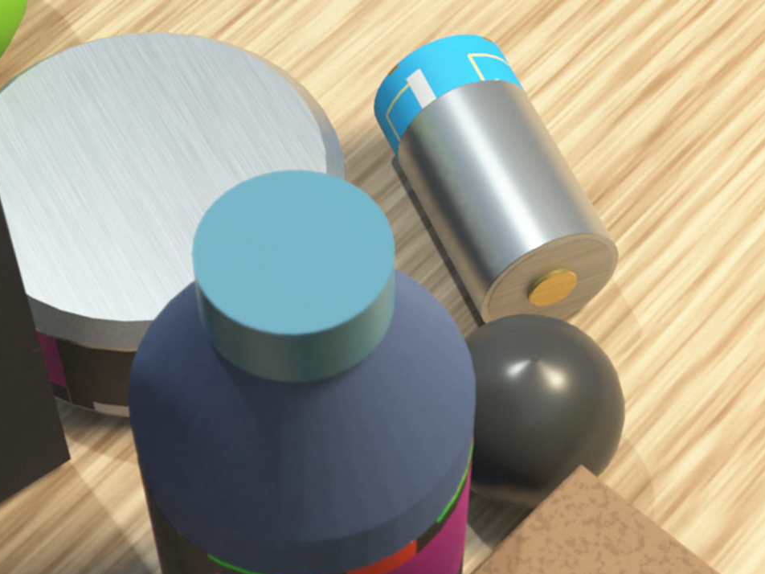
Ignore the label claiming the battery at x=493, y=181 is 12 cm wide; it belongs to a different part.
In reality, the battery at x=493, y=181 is 3.2 cm wide.
